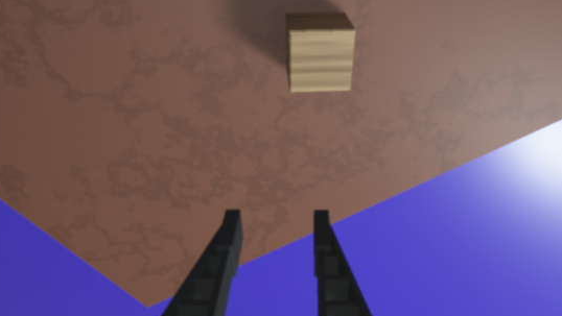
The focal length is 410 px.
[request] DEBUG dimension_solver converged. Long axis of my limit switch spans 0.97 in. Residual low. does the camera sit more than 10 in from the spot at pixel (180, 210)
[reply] yep
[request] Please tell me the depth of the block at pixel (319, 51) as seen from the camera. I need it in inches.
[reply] The block at pixel (319, 51) sits about 9.5 in away.
